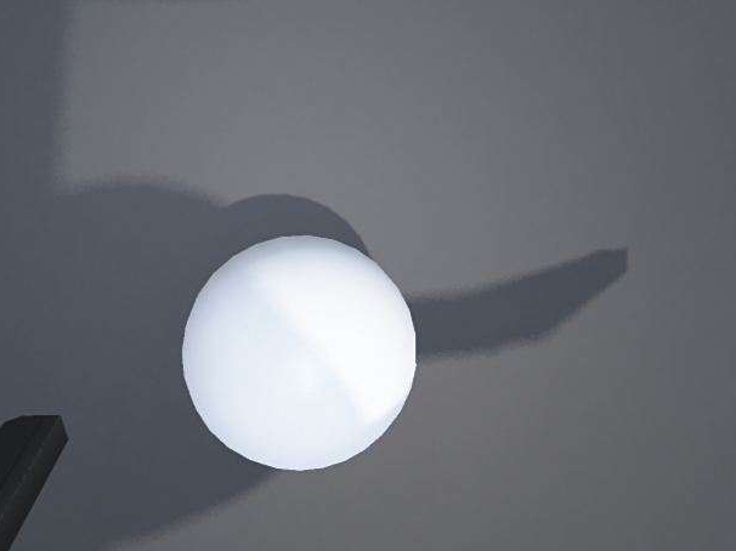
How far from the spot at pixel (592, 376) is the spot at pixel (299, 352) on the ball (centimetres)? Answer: 8.2 cm
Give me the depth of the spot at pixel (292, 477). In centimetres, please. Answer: 14 cm
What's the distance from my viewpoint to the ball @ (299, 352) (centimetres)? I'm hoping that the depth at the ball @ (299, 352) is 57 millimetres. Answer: 9.3 cm
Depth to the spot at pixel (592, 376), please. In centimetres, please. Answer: 14.7 cm
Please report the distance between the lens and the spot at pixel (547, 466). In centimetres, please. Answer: 15.1 cm
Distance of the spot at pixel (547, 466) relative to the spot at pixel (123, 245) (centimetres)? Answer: 10.5 cm
